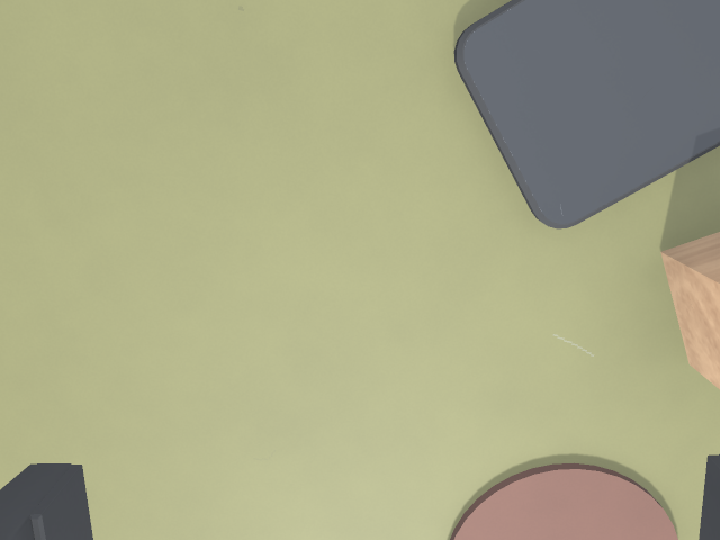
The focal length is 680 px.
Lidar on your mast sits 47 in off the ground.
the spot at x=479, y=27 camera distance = 8.1 in.
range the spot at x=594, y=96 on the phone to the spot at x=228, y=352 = 5.8 in.
